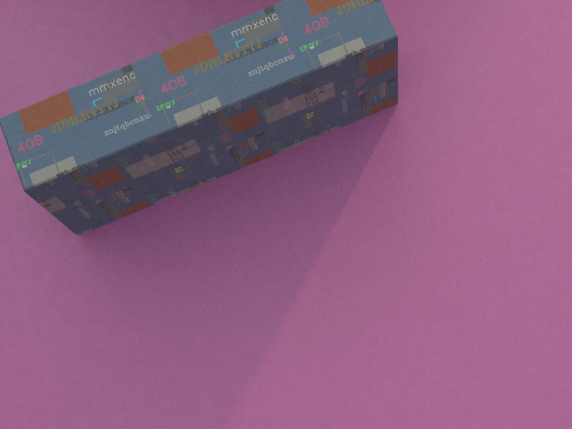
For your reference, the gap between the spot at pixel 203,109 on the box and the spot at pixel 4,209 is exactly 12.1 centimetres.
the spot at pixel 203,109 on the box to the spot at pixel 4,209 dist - 12.1 centimetres
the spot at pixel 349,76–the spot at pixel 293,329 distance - 10.3 centimetres
